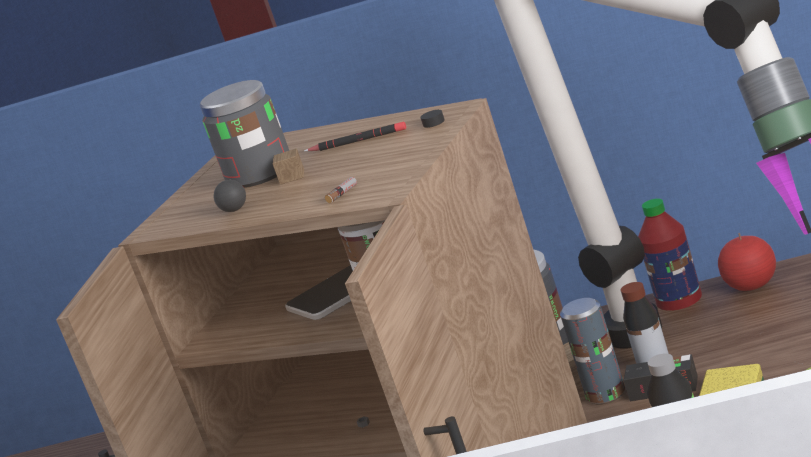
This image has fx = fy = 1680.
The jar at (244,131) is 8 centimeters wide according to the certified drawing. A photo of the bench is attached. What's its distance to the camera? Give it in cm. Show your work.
Real span = 8.0 cm (your figure)
Edge pixels: (212, 146), (279, 122)
Span in pixels = sqrt((279 - 212)**2 + (146 - 122)**2) = 71 px
Distance = focal length * real span / span in pixels = 1680 * 8.0 / 71 = 189.3 cm
